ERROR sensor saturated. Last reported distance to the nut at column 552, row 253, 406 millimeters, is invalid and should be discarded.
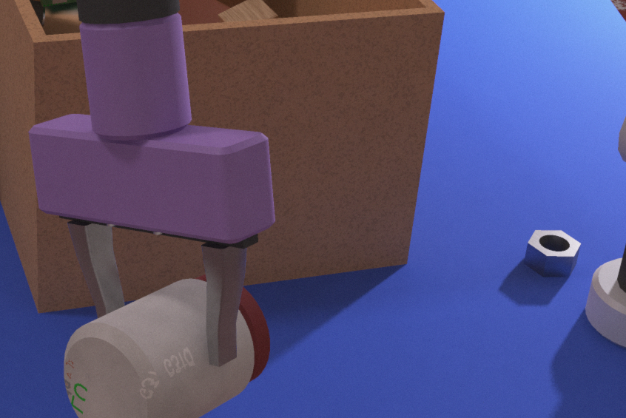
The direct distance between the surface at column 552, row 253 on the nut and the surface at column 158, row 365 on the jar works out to 499 millimeters.
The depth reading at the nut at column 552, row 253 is 1127 millimeters.
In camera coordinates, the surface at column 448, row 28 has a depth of 1545 millimeters.
